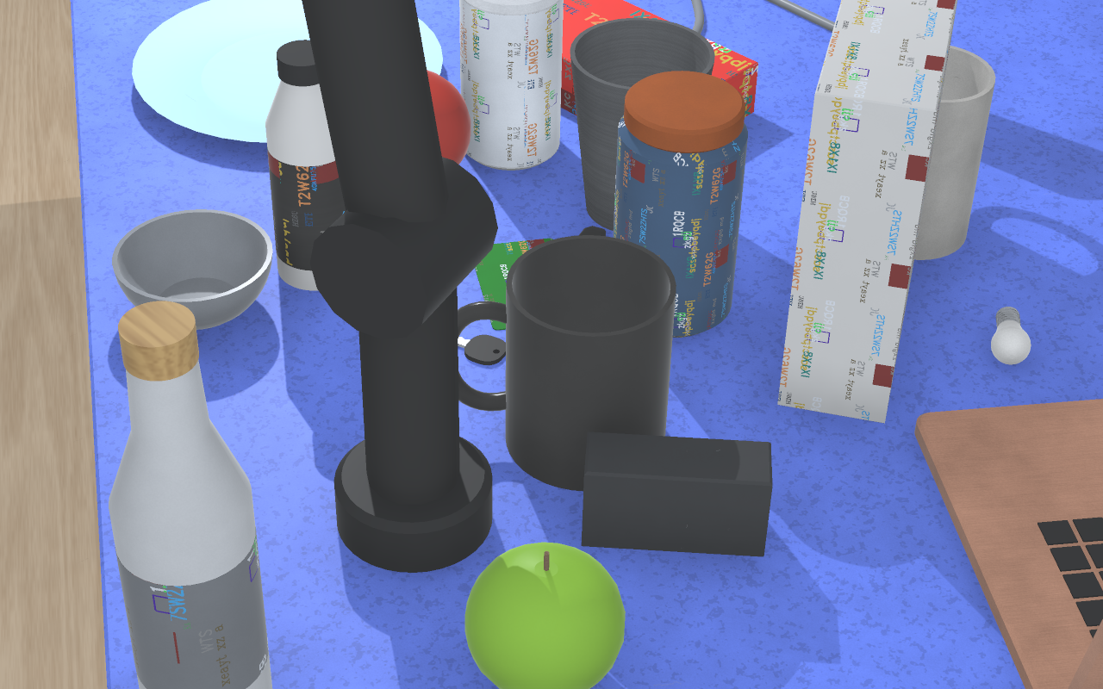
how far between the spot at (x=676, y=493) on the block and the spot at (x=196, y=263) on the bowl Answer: About 36.4 cm.
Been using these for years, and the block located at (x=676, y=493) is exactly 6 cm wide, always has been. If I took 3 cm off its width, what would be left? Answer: 3 cm.
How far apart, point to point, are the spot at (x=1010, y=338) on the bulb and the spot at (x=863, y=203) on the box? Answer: About 16.9 cm.
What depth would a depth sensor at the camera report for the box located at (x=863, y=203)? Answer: About 99.8 cm.
